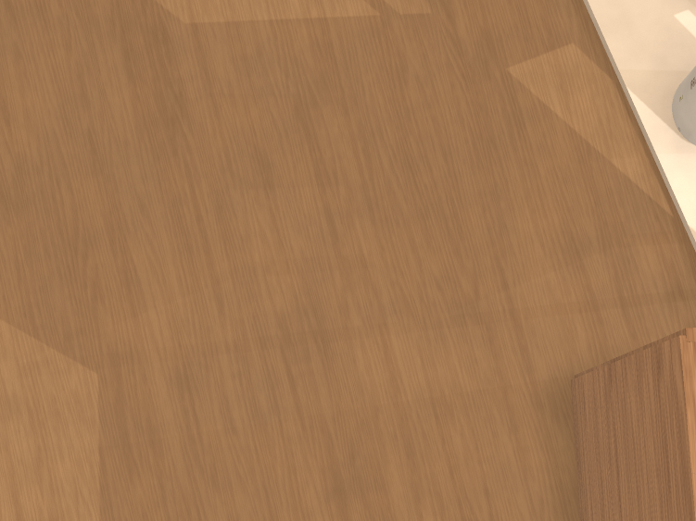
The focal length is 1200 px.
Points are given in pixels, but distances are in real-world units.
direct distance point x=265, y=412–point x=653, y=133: 40 cm.
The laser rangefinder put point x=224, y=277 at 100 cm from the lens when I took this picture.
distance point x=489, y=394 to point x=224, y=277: 24 cm.
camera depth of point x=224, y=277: 100 cm.
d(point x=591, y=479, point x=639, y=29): 39 cm.
